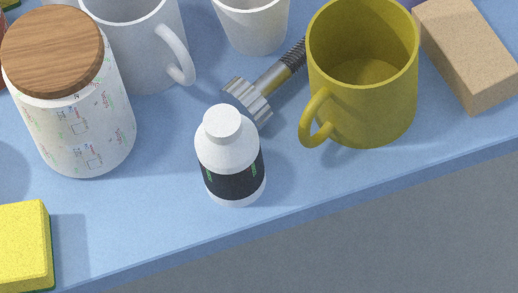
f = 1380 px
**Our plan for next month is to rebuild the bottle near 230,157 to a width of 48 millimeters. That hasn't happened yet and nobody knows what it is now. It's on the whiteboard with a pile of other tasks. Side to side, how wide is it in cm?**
5 cm

